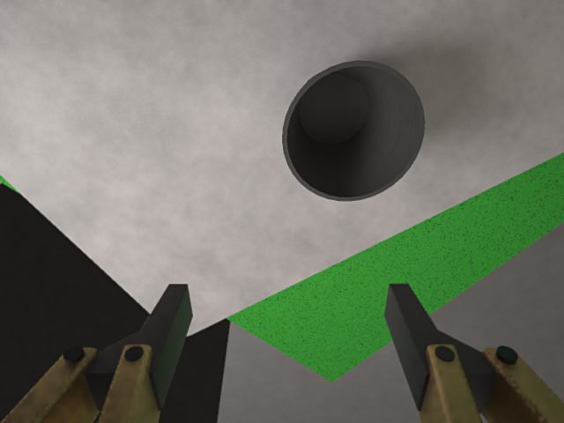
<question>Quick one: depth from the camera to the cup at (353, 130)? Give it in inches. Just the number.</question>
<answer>11.4</answer>
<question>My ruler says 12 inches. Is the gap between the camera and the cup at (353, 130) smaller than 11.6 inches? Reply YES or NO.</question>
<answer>NO</answer>
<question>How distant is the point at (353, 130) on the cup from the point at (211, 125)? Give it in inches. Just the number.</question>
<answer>4.8</answer>
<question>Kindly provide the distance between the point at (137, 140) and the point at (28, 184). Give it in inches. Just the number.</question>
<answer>4.5</answer>
